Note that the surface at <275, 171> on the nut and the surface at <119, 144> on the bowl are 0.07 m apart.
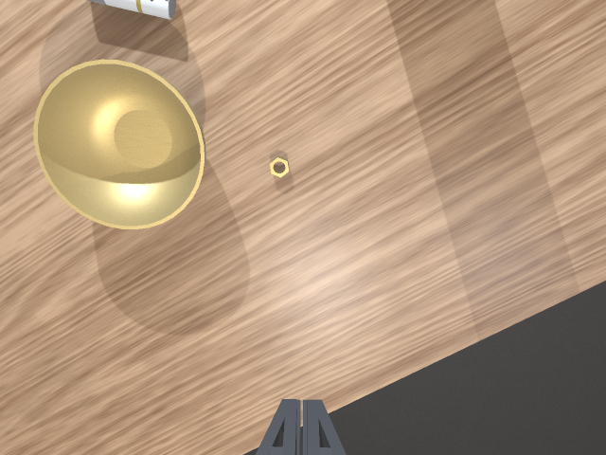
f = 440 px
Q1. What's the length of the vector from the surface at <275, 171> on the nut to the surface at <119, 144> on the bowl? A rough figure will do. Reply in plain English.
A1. It's 0.07 m.

